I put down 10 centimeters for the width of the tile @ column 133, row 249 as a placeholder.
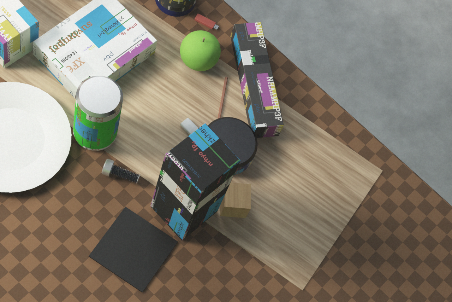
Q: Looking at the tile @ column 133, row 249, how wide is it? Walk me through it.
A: Distance ≈ 148.6 cm
Endpoints: (107, 231), (160, 267)
Span in the image = √((160 − 107)² + (267 − 231)²) = 64 px
Focal length ≈ 1030 px
Physical span = distance × span in the image ÷ focal length = 148.6 × 64 ÷ 1030 = 9.2 cm
